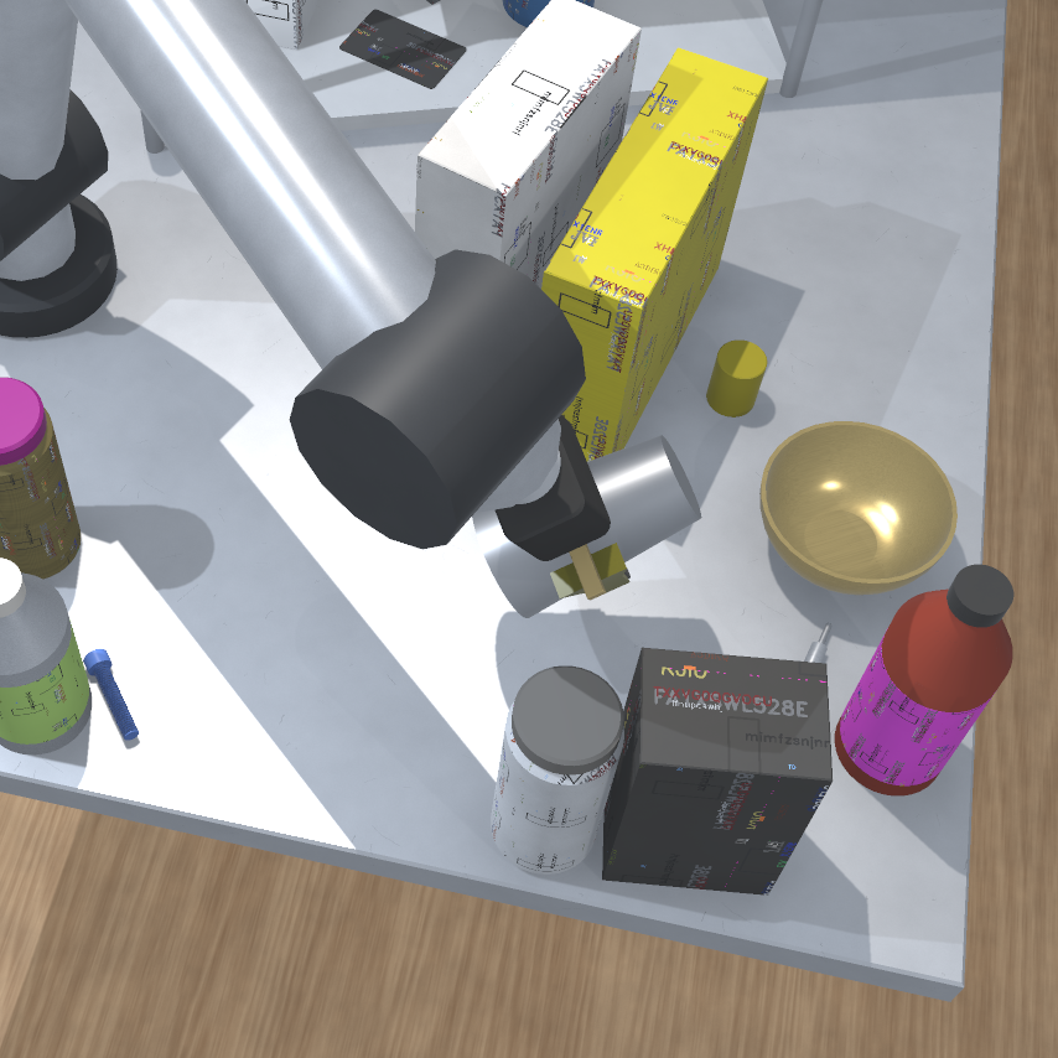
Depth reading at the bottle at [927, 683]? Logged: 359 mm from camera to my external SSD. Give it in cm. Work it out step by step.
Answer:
Actual span ~ 6.4 cm
Edge pixels: (879, 643), (981, 712)
Span in pixels = sqrt((981 - 879)**2 + (712 - 643)**2) = 123 px
Focal length ~ 1690 px
Distance = focal length * actual span / span in pixels = 1690 * 6.4 / 123 = 87.9 cm
